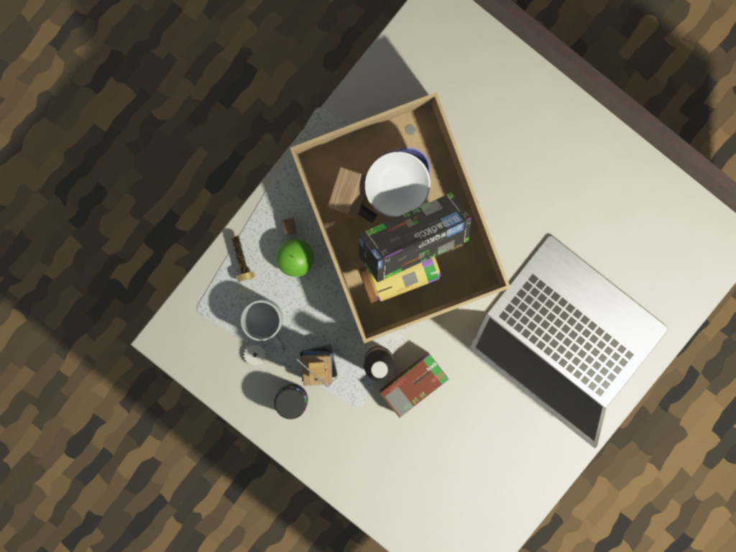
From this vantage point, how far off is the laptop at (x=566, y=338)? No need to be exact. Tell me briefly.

Measured from the camera, the laptop at (x=566, y=338) is 3.2 metres away.

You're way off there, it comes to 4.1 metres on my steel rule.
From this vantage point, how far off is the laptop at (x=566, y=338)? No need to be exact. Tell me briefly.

The camera is separated from the laptop at (x=566, y=338) by 4.1 metres.

